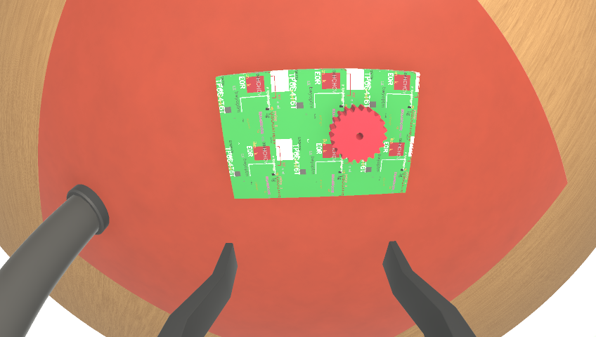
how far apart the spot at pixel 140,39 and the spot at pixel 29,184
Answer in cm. From the spot at pixel 140,39 to the spot at pixel 29,184 it is 225.4 cm.
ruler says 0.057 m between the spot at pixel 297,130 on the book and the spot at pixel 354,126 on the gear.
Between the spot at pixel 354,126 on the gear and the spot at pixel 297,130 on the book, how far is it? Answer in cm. Going straight from the spot at pixel 297,130 on the book to the spot at pixel 354,126 on the gear covers 5.7 cm.
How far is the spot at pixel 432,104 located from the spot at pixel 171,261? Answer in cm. The Euclidean distance from the spot at pixel 432,104 to the spot at pixel 171,261 measures 44.4 cm.
